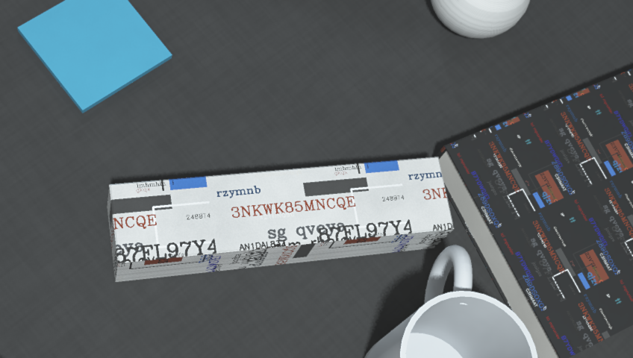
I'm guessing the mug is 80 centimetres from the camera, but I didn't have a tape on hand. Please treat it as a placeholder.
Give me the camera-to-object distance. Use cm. 60.2 centimetres.
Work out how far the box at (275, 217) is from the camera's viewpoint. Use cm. 60.6 centimetres.
